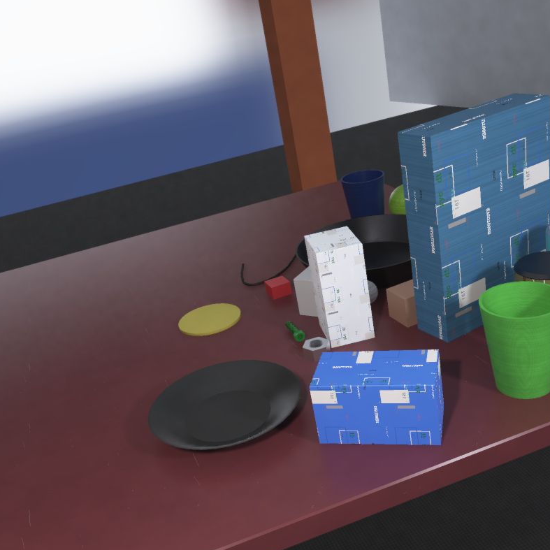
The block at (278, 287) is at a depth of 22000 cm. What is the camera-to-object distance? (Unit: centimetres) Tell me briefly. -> About 110.1 cm, going by the photo. Is 22000 cm a typo?
